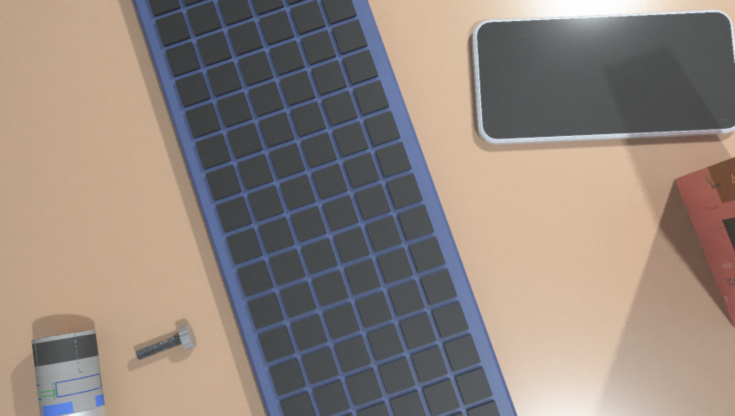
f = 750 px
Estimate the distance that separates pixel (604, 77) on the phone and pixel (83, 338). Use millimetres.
328
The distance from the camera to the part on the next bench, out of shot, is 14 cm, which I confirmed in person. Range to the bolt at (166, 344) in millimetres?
418
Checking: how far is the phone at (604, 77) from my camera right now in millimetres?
436
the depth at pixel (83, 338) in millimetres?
403
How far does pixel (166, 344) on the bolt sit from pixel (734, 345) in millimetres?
322
